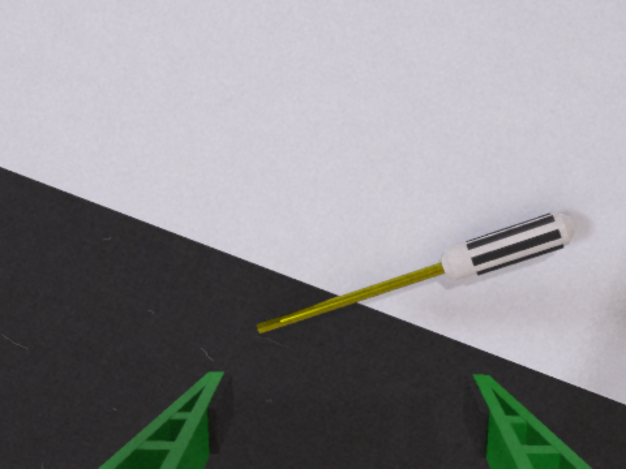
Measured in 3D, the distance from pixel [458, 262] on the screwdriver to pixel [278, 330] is 3.1 inches.
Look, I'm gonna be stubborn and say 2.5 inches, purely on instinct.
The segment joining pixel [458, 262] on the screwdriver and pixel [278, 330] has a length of 3.1 inches.
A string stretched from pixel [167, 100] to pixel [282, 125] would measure 1.4 inches.
